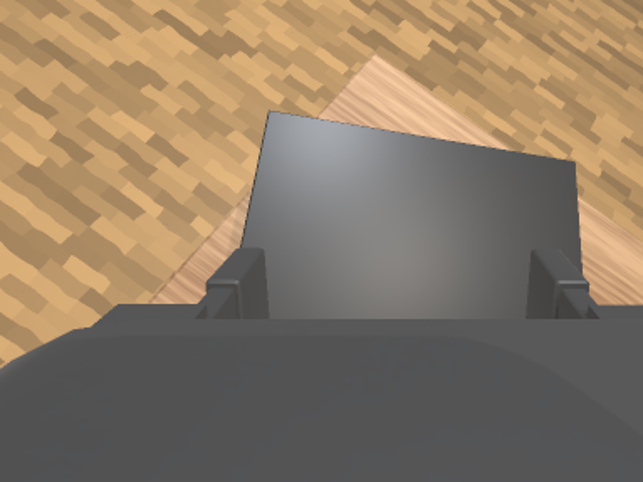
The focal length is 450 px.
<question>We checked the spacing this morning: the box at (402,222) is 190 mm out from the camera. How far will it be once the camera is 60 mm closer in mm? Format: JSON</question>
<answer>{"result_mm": 130}</answer>
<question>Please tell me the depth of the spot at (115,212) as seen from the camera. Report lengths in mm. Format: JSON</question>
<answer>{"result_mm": 942}</answer>
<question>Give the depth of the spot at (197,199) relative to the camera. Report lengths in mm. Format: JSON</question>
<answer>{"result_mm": 953}</answer>
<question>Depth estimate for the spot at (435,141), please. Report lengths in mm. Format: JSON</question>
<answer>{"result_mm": 199}</answer>
